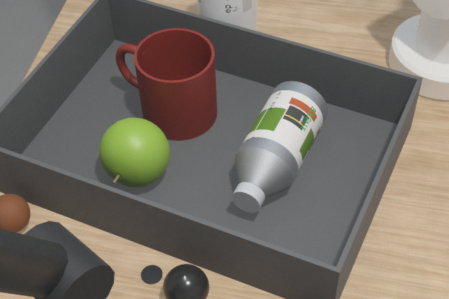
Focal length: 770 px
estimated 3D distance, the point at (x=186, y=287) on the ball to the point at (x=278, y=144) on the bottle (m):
0.172
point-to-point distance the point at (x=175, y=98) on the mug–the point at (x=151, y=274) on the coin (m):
0.185
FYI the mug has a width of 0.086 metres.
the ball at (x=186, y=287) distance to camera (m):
0.689
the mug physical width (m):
0.086
